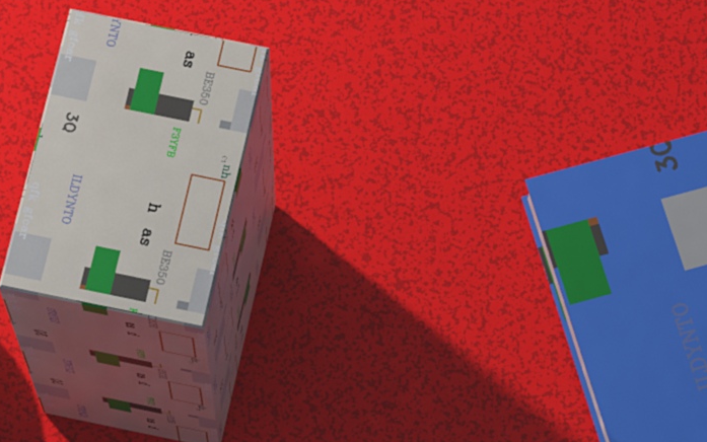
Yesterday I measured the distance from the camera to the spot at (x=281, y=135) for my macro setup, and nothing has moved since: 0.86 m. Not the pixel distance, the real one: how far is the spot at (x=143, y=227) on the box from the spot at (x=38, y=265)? 0.028 m
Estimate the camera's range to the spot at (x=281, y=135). 0.86 m
